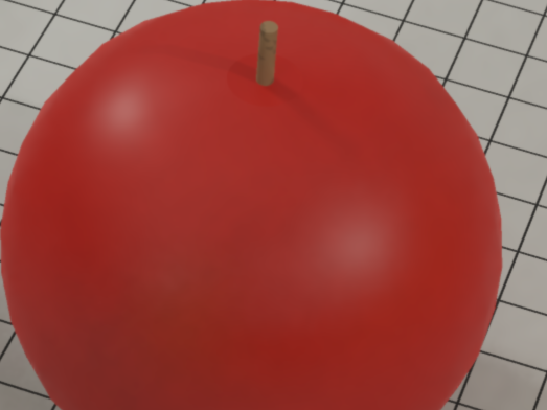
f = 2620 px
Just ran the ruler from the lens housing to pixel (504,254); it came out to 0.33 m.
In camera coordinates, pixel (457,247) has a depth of 0.28 m.
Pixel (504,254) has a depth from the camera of 0.33 m.
